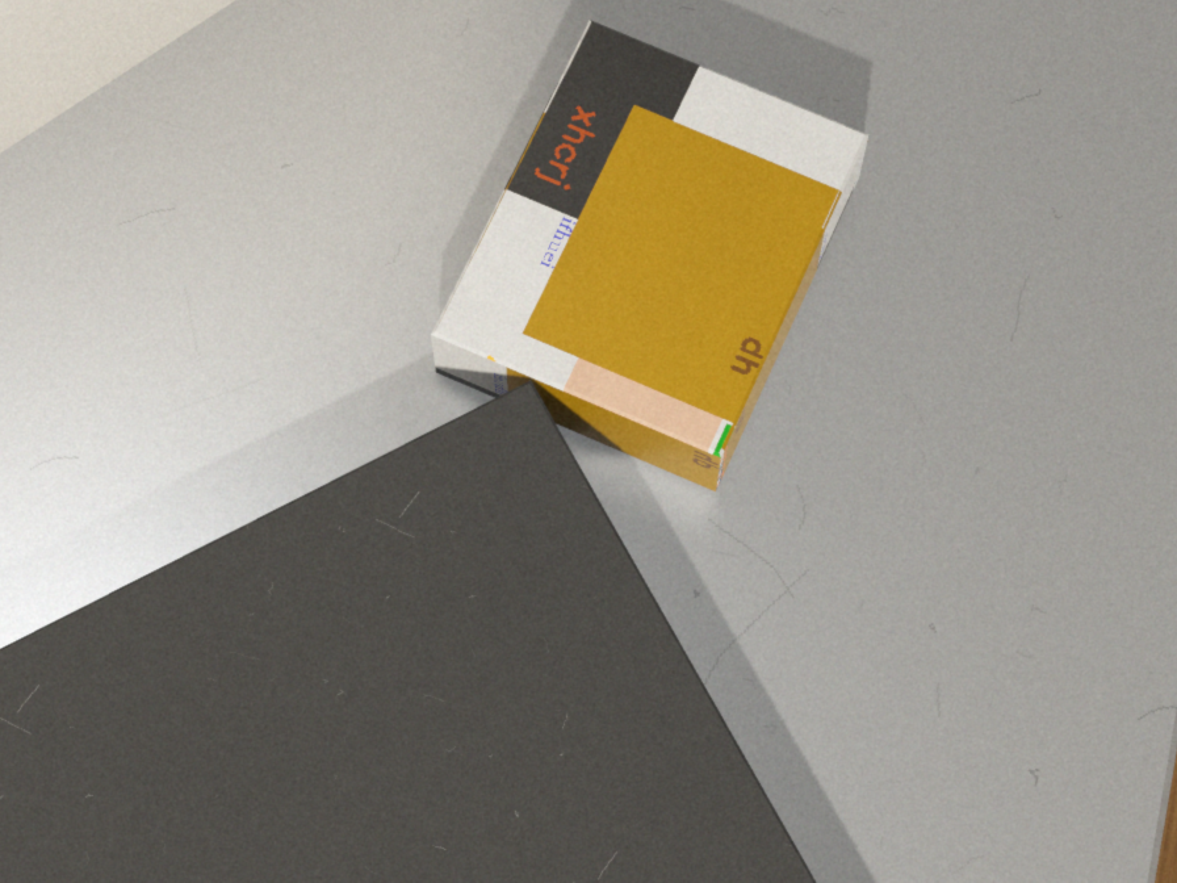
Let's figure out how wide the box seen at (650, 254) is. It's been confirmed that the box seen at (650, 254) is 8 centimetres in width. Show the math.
Actual size = 8.0 cm (your figure)
No estimate is needed, so the answer is 8.0 cm.
